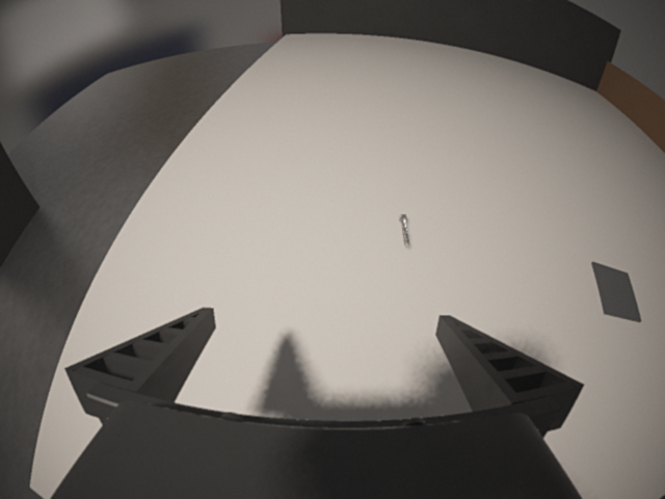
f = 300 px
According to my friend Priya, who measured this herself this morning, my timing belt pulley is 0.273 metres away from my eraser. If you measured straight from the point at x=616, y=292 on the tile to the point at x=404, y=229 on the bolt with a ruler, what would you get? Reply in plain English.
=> Straight line: 0.197 metres.
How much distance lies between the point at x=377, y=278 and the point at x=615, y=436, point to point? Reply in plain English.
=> Roughly 0.203 metres in a straight line.
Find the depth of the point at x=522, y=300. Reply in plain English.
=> Looks like 0.174 metres.
